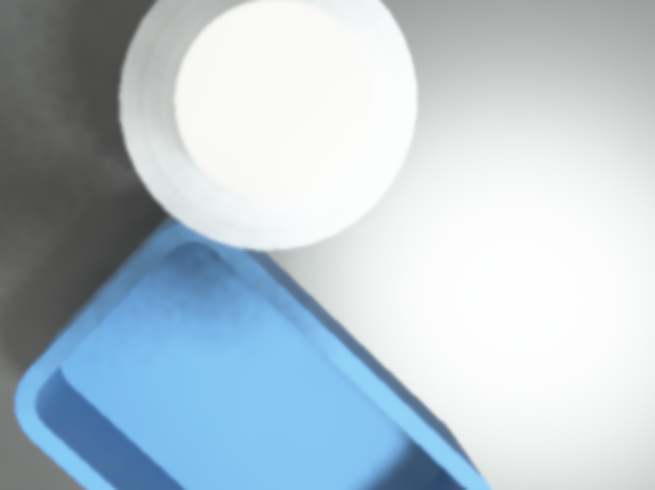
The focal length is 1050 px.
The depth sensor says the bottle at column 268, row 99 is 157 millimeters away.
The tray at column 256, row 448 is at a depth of 278 millimeters.
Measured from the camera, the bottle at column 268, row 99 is 157 millimeters away.
